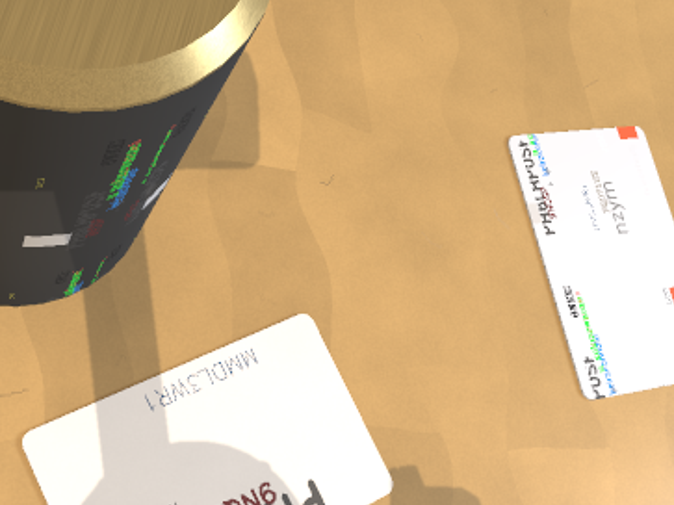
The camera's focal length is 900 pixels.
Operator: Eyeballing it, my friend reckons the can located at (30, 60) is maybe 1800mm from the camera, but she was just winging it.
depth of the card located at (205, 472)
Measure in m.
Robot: approximately 0.223 m
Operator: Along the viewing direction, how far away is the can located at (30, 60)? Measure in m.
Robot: approximately 0.123 m
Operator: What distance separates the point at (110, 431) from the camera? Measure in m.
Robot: approximately 0.217 m
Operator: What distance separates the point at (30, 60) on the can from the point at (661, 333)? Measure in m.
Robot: approximately 0.232 m
